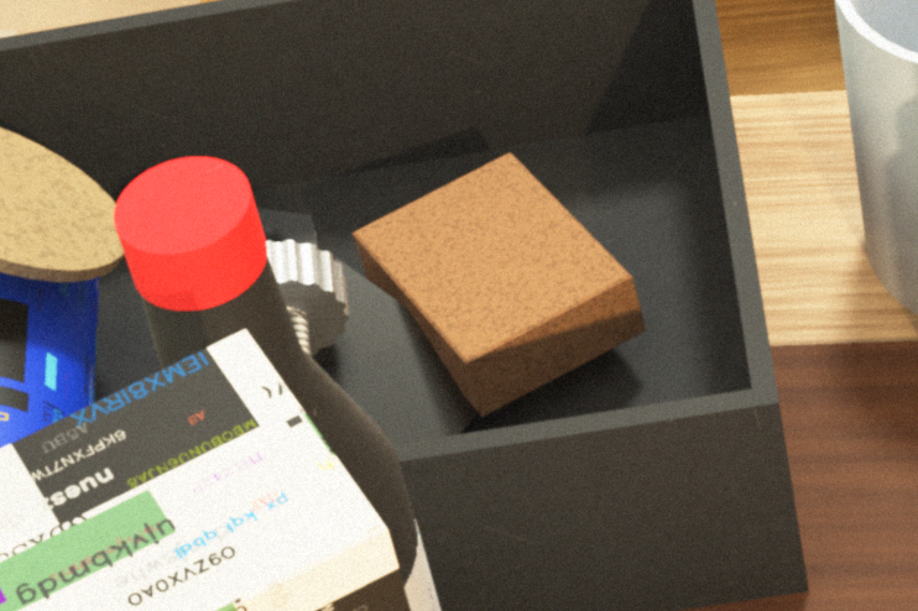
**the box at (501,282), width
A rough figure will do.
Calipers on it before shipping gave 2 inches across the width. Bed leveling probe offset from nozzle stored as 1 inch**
2 inches

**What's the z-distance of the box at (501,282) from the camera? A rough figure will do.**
~35 inches

